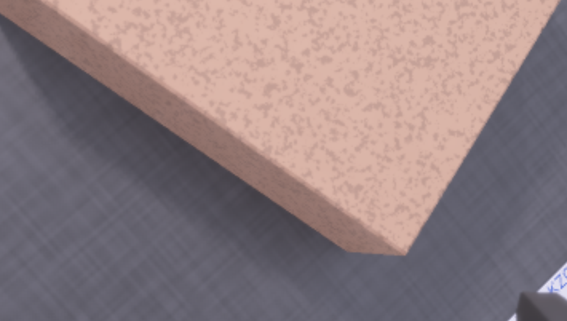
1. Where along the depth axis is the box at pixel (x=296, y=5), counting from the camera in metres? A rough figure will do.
0.19 meters.
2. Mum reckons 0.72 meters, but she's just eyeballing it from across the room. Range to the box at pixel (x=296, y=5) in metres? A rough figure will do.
0.19 meters.
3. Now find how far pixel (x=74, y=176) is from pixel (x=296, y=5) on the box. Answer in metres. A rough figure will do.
0.08 meters.
